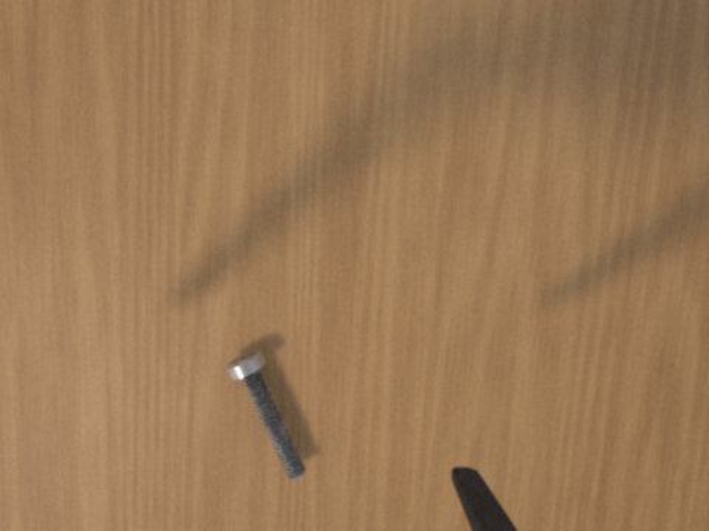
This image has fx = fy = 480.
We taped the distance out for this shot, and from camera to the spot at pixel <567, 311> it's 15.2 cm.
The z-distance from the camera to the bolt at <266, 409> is 14.4 cm.
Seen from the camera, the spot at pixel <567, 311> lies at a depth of 15.2 cm.
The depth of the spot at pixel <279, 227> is 14.4 cm.
